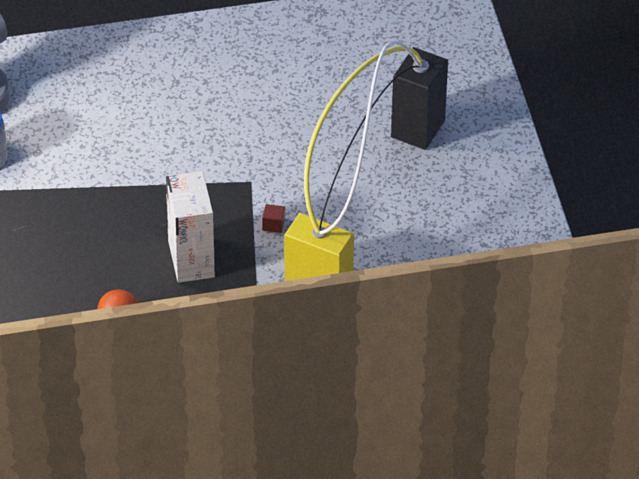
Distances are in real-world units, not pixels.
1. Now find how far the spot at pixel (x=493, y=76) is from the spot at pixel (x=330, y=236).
0.57 metres
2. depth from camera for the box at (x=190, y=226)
4.99 metres
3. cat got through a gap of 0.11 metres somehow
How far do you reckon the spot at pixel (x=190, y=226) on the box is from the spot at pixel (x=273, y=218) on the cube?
0.2 metres
